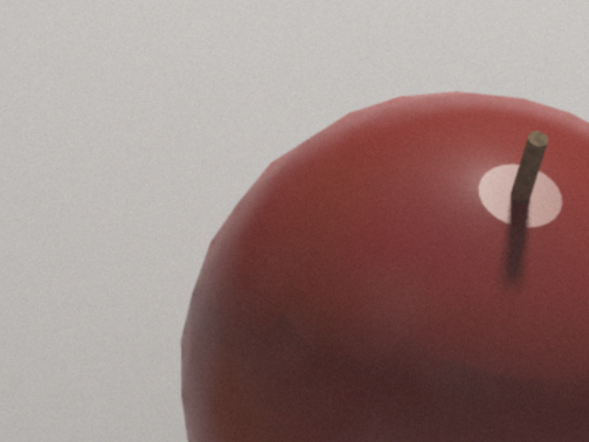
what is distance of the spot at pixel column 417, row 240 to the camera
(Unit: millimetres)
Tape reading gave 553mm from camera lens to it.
553mm.

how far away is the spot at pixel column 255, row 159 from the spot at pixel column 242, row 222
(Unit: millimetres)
78mm.

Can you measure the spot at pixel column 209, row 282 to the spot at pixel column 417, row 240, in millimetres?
32mm.

